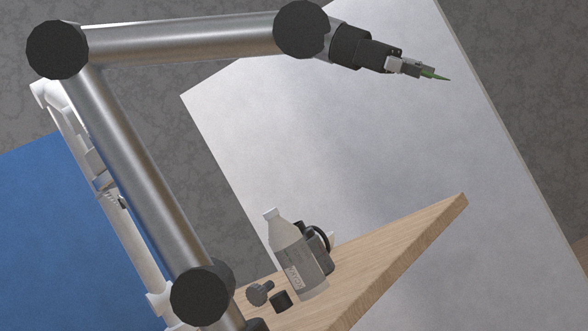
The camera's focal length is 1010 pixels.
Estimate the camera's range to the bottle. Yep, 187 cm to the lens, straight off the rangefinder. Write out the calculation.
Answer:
Distance from the camera ~ 187.0 cm (from the question)
So the depth is 187.0 cm.
